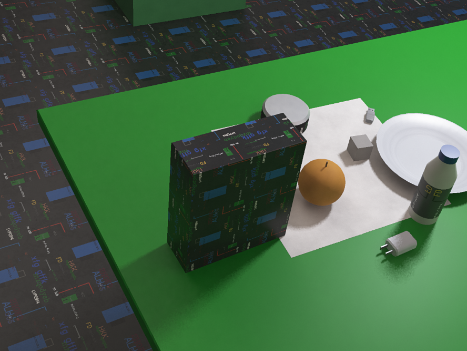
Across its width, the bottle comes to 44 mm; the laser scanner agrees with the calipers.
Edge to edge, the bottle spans 44 mm.
